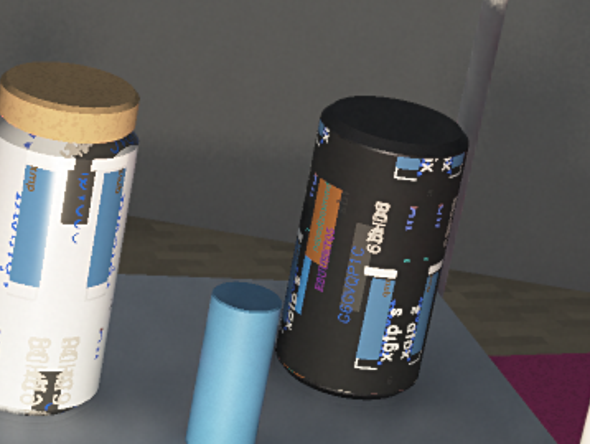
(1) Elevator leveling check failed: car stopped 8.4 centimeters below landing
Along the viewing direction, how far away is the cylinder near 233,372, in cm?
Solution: 83.8 centimeters
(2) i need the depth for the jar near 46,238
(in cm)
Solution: 82.5 centimeters
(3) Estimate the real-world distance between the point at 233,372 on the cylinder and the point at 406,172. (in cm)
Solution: 11.7 centimeters
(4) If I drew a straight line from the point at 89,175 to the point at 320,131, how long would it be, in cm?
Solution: 12.6 centimeters
